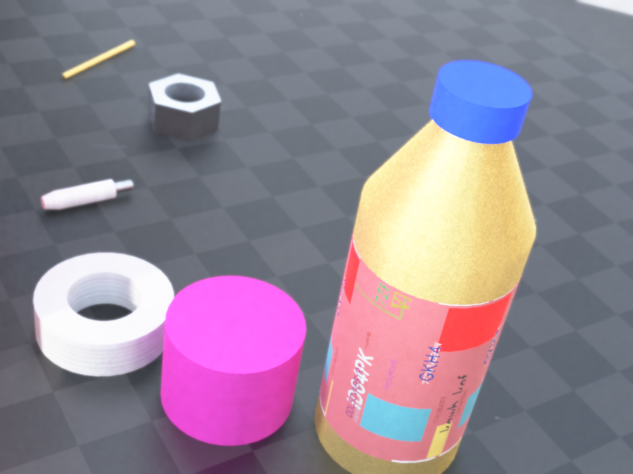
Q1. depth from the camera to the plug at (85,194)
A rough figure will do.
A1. 47 centimetres

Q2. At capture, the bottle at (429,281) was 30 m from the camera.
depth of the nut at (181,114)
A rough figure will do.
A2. 53 centimetres

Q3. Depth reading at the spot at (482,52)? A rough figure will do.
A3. 70 centimetres

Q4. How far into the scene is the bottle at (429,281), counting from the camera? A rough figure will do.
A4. That 30 m doesn't fit this picture. I'd estimate 30 centimetres.

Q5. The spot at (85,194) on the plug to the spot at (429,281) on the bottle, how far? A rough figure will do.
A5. 24 centimetres

